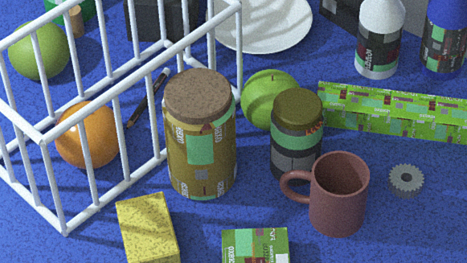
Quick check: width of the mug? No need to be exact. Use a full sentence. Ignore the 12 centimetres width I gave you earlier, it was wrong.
The width of the mug is 9 centimetres.
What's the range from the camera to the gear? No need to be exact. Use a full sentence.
The gear has a depth from the camera of 115 centimetres.
